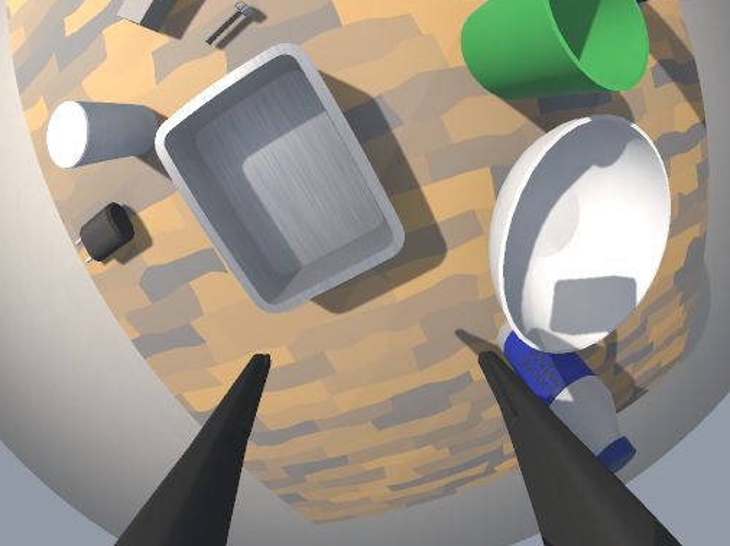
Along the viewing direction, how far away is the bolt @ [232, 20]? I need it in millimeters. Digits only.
156
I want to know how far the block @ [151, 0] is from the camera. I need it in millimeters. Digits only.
125
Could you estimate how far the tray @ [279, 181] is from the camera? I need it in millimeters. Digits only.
212
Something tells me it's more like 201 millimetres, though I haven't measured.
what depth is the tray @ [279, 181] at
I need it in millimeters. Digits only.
212
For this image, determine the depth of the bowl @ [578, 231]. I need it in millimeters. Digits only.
246
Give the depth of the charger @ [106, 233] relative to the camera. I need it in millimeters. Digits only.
191
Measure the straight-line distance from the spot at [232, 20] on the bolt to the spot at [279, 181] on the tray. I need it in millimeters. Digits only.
123
